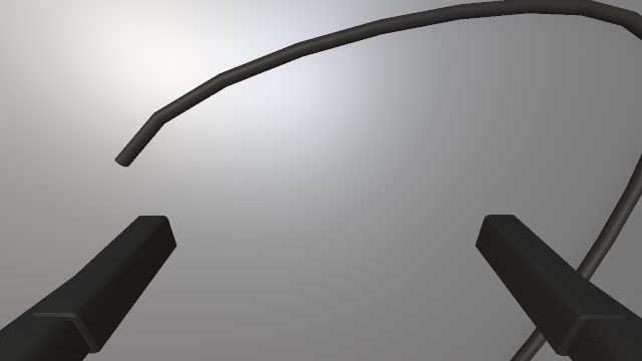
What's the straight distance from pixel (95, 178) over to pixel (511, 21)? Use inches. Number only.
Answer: 7.1
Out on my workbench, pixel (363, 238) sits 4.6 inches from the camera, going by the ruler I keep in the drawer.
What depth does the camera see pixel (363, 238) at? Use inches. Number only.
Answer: 4.6
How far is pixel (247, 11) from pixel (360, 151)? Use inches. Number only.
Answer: 2.8
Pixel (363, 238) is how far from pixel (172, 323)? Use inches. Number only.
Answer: 3.6
